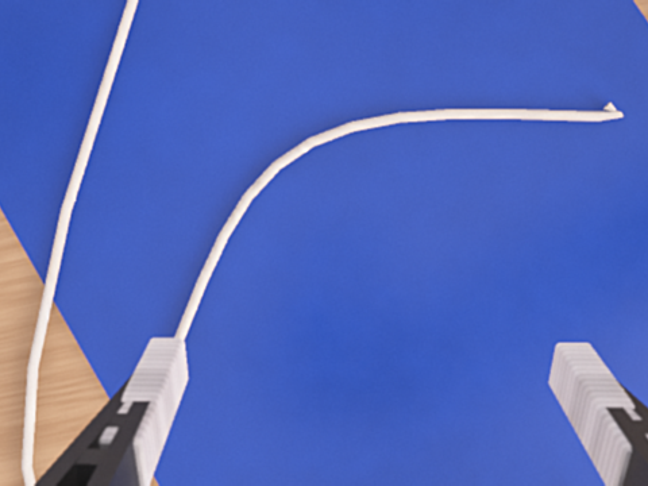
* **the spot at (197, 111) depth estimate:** 24.9 cm
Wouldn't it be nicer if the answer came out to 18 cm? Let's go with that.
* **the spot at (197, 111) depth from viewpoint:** 24.9 cm
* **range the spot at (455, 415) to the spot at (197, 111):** 16.6 cm
